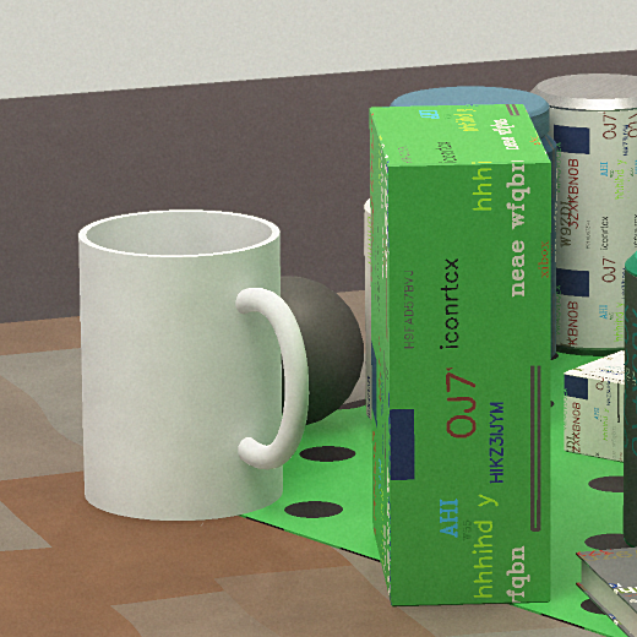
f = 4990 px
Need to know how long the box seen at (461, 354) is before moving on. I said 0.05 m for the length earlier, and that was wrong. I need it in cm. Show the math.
Distance ~ 197.2 cm
Edge pixels: (460, 105), (460, 604)
Apparent size = 604 - 105 = 499 px
Real size = distance * apparent size / focal length = 197.2 * 499 / 4990 = 19.7 cm
